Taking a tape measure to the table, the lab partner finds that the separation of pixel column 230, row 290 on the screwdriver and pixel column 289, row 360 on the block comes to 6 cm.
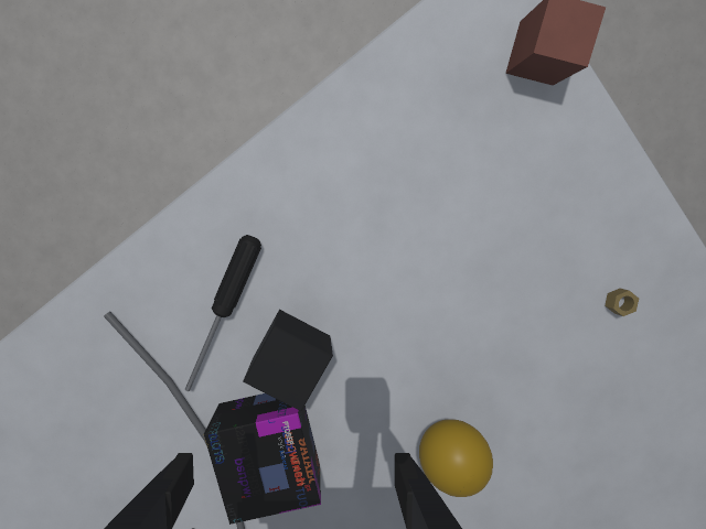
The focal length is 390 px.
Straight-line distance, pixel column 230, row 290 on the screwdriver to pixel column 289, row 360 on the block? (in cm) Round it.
6
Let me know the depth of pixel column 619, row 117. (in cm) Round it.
27
